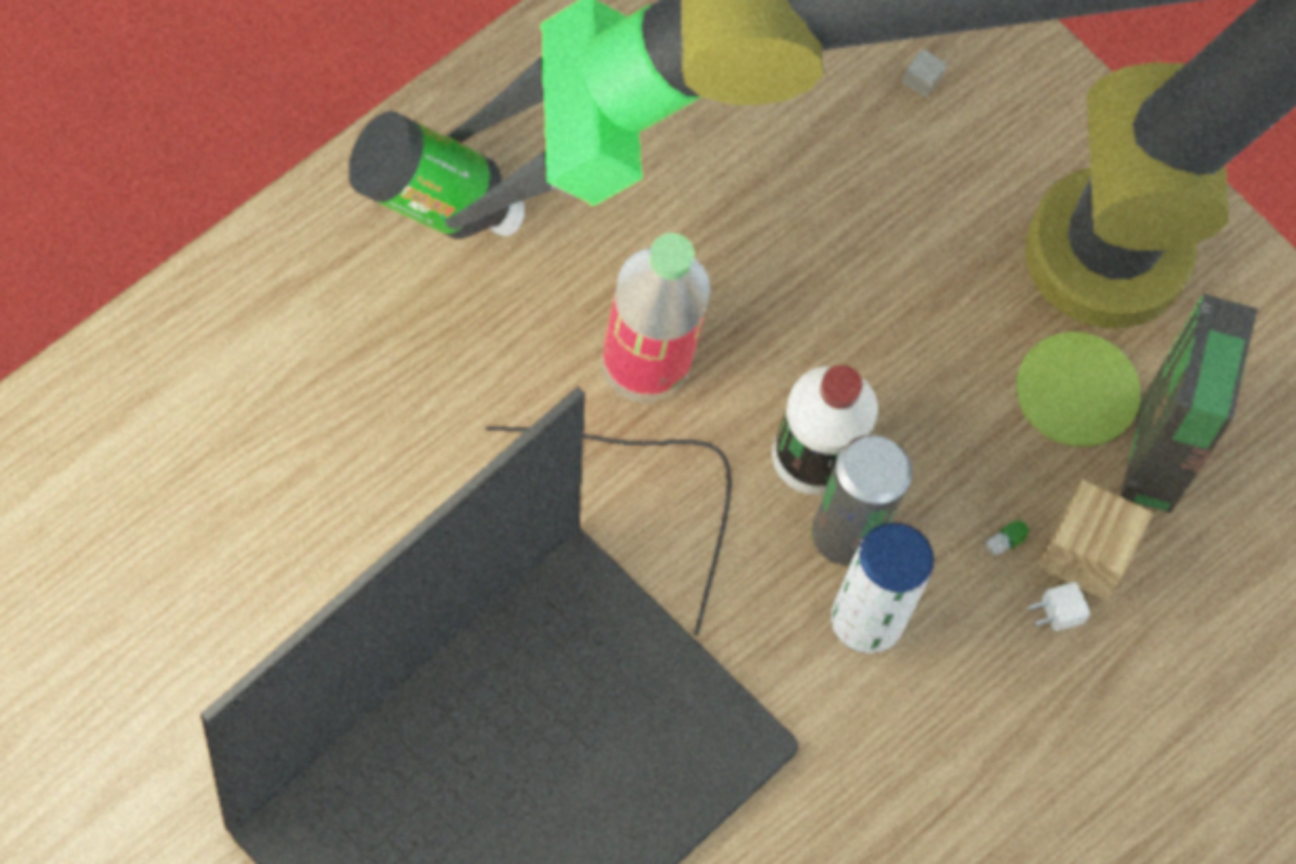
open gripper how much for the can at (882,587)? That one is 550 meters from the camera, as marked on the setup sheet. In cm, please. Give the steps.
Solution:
550 meters can't be right, so I'll go by the picture.
Distance from the camera ≈ 241.5 cm
Endpoints: (848, 570), (915, 604)
Size in the image = √((915 − 848)² + (604 − 570)²) = 75 px
Focal length ≈ 3460 px
Actual size = distance from the camera × size in the image ÷ focal length = 241.5 × 75 ÷ 3460 = 5.2 cm
